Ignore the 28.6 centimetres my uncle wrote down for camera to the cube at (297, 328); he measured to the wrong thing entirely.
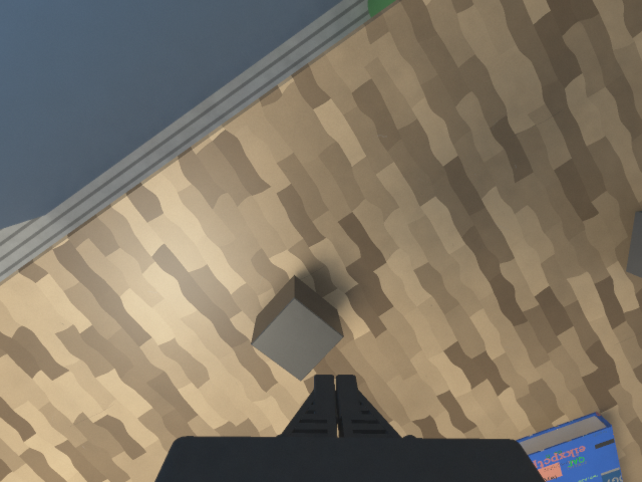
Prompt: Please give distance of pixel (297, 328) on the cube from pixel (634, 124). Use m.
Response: around 0.227 meters

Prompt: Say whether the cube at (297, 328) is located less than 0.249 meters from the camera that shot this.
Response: yes

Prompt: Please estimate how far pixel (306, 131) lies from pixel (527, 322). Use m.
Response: around 0.187 meters

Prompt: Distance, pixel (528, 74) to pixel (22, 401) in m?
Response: around 0.359 meters

